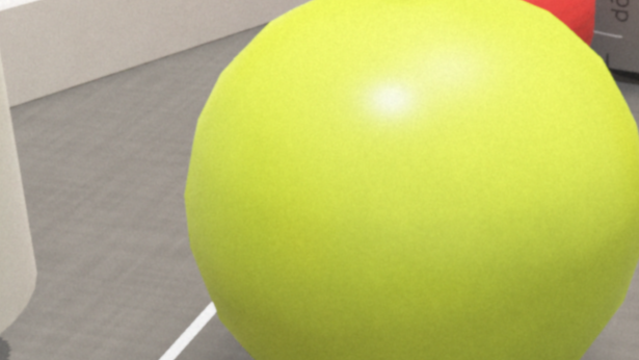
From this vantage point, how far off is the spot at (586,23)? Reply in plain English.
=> The camera is 329 millimetres from the spot at (586,23).
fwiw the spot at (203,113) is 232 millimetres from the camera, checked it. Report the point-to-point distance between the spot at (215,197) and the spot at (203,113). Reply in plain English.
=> It comes to 21 millimetres.
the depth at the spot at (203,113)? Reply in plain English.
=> 232 millimetres from the camera.
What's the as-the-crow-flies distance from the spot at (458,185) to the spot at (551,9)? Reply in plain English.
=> Straight line: 131 millimetres.
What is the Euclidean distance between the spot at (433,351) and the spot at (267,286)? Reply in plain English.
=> It comes to 26 millimetres.
